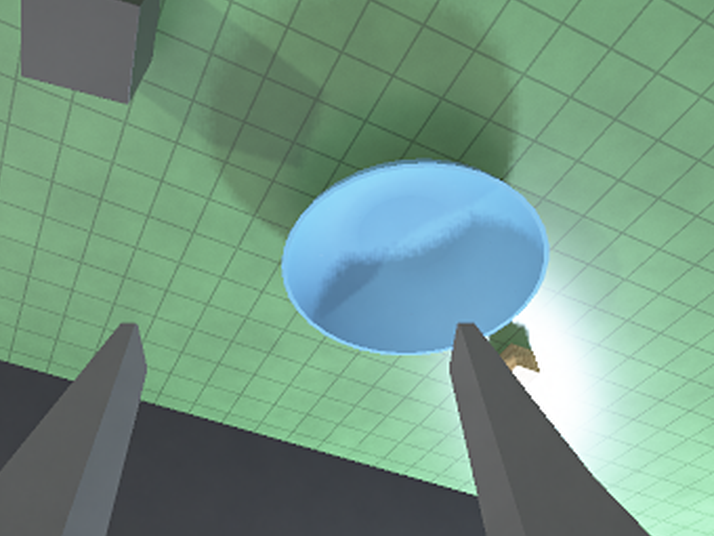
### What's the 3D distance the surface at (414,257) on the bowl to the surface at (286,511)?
Around 50.9cm, point to point.

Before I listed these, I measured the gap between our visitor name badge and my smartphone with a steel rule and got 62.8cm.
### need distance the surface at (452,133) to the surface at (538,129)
The distance is about 5.2cm.

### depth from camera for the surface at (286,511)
Its depth is about 81.7cm.

